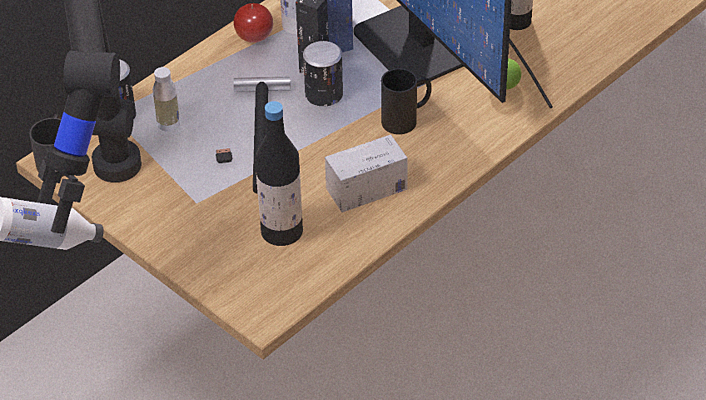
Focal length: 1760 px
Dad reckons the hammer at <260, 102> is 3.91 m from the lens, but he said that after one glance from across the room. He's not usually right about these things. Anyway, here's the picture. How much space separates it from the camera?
3.37 m

